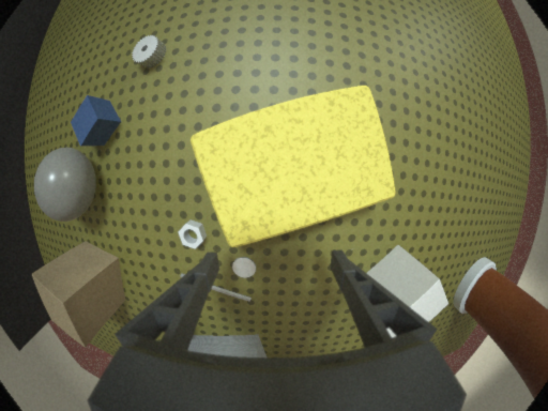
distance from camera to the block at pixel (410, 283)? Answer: Around 122 millimetres.
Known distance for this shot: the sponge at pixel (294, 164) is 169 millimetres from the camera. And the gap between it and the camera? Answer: Based on your figure, 169 millimetres.
